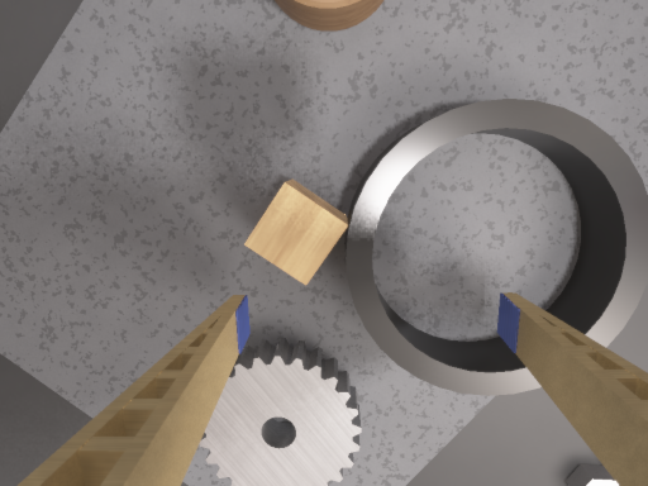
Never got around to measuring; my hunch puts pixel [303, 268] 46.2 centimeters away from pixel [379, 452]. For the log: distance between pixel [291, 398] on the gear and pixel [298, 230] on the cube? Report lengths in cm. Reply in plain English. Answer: Approximately 6.2 centimeters.
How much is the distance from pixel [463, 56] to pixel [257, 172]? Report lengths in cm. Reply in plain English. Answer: About 8 centimeters, straight-line.
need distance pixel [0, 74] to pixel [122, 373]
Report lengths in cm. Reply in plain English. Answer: 11.7 centimeters or so.
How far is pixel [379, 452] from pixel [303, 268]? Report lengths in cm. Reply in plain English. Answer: Straight line: 8.9 centimeters.
